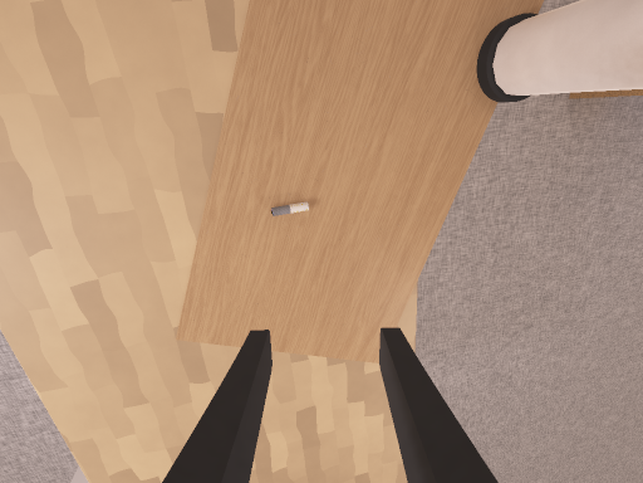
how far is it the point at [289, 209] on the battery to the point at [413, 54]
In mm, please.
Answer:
A straight line from the point at [289, 209] on the battery to the point at [413, 54] would be 223 millimetres long.
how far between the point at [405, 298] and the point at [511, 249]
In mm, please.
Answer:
As the crow flies, the point at [405, 298] to the point at [511, 249] is 1456 millimetres.
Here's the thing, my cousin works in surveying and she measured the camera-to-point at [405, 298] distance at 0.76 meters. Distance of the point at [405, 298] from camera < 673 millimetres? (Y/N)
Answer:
N.
